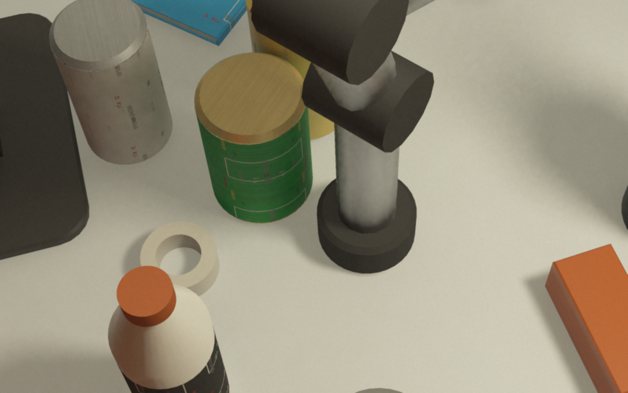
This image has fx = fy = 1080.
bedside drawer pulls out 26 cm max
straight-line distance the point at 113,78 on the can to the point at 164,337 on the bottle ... 21 cm
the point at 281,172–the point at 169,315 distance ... 18 cm
